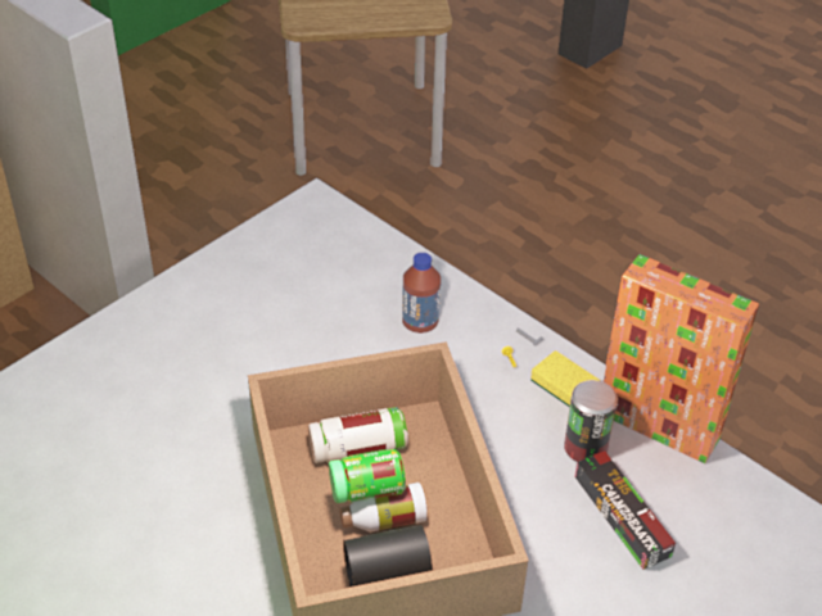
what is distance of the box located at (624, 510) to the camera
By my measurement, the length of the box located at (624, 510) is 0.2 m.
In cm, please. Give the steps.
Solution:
Real size: about 20.0 cm (from the question)
Endpoints: (587, 458), (662, 560)
Apparent size = sqrt((662 - 587)^2 + (560 - 458)^2) = 127 px
Focal length: about 1290 px
Distance from the camera = focal length * real size / apparent size = 1290 * 20.0 / 127 = 203.1 cm
